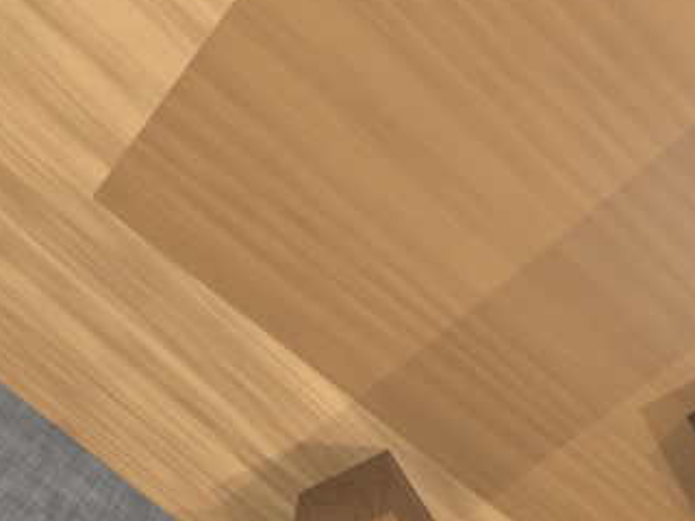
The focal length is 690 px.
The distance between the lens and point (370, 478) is 23.9 cm.
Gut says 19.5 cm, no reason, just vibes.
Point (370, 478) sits 23.9 cm from the camera.
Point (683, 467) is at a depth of 24.9 cm.
